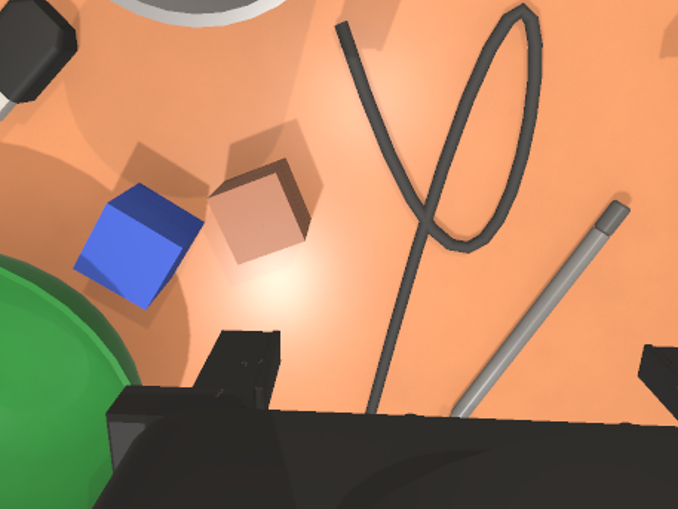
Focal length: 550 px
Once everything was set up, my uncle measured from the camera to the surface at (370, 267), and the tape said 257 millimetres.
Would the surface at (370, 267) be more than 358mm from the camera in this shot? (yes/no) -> No.
